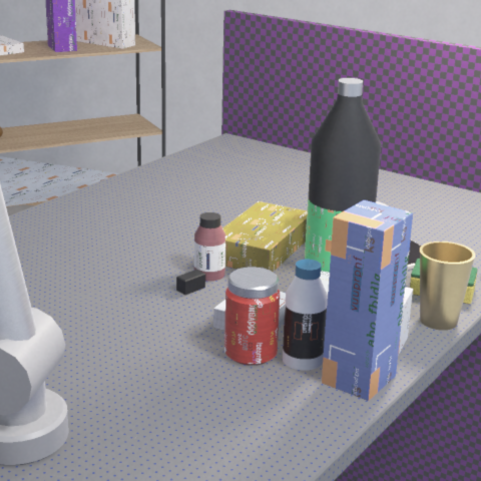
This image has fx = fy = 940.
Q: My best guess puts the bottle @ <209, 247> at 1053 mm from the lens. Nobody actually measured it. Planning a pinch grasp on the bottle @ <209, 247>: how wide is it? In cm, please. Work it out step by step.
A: Distance ≈ 132.5 cm
Edges: (194, 247), (224, 247)
Size in the image = 224 - 194 = 30 px
Physical size = distance * size in the image / focal length = 132.5 * 30 / 940 = 4.2 cm
